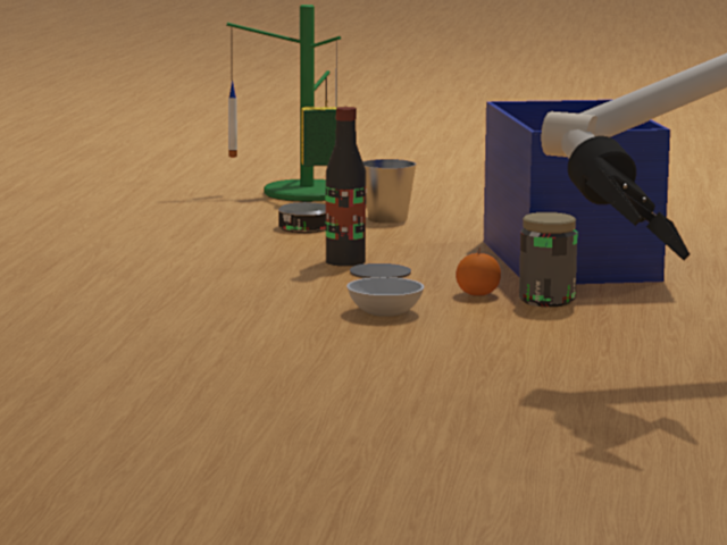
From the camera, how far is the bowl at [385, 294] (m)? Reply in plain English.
It's roughly 2.64m from the lens.
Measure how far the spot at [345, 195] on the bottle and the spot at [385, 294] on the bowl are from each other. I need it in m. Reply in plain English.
0.26m
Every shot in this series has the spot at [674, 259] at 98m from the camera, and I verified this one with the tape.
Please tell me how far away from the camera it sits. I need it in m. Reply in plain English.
About 2.93m, going by the photo. Is 98m a typo?
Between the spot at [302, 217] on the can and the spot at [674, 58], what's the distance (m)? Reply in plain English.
2.53m or so.
